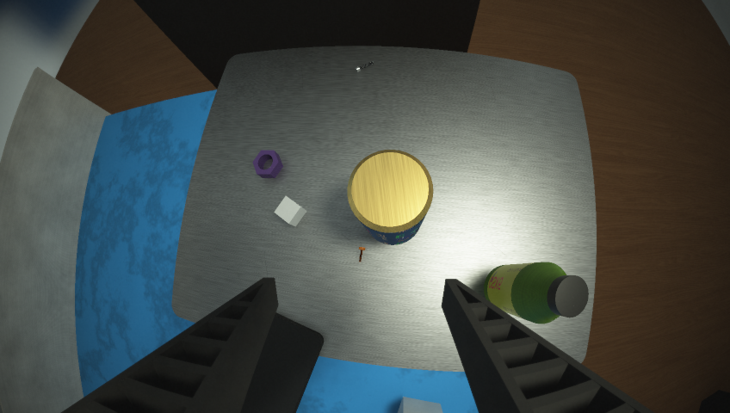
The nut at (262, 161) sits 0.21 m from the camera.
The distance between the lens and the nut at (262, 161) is 0.21 m.
